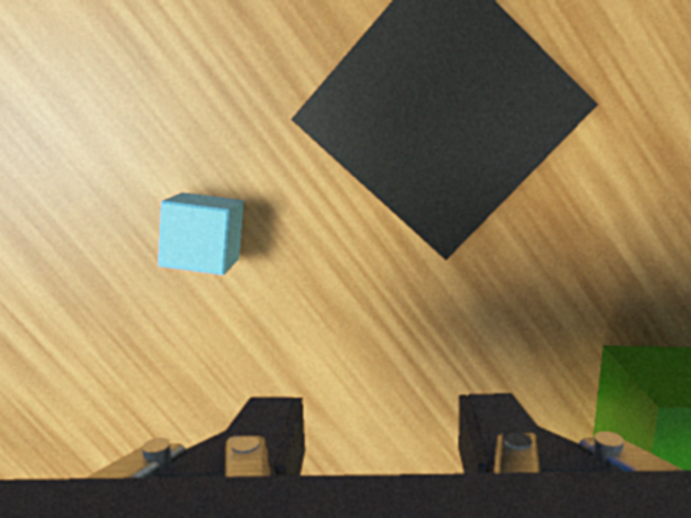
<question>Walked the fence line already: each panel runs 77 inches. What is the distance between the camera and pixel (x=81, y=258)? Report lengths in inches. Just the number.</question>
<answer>7.6</answer>
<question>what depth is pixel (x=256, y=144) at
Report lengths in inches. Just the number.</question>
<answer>7.1</answer>
